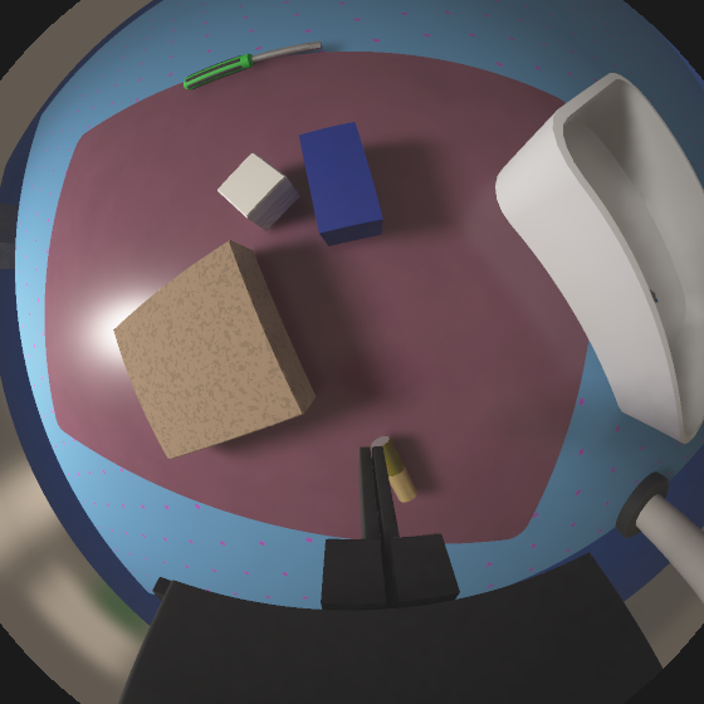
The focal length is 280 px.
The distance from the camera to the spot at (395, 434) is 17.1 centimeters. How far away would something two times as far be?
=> 34.2 centimeters
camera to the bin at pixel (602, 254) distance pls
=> Approx. 9 centimeters
